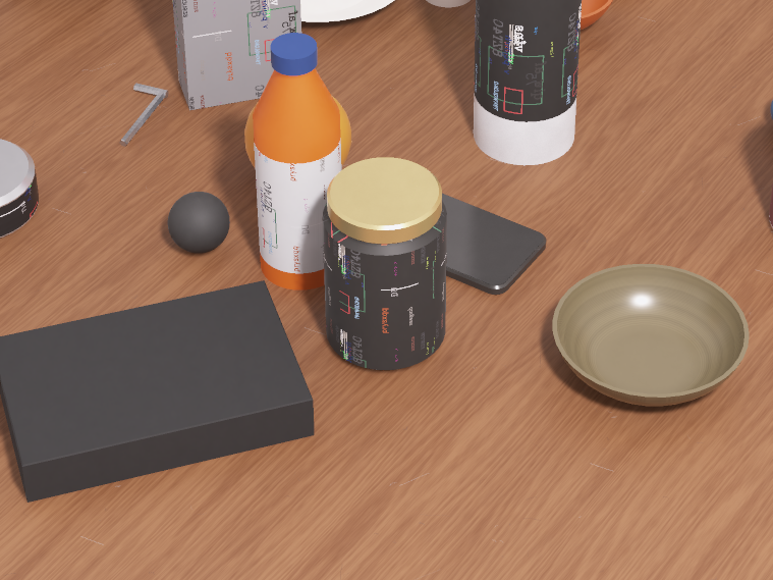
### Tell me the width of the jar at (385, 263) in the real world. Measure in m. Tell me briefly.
Just about 0.08 m.

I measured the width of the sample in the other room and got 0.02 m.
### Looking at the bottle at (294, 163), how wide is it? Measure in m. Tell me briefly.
Roughly 0.06 m.

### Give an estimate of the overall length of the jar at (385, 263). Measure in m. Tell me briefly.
Roughly 0.14 m.

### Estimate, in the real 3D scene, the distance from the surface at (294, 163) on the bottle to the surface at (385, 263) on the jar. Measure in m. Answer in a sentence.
It comes to 0.11 m.

